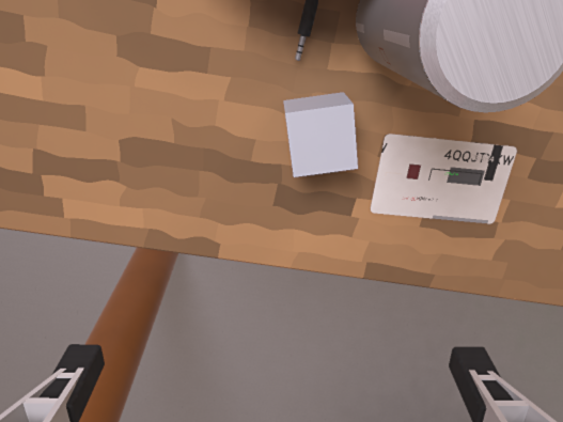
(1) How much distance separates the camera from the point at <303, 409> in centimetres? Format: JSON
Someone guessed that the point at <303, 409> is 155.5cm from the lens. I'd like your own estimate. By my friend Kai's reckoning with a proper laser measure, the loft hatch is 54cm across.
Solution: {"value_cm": 135.2}
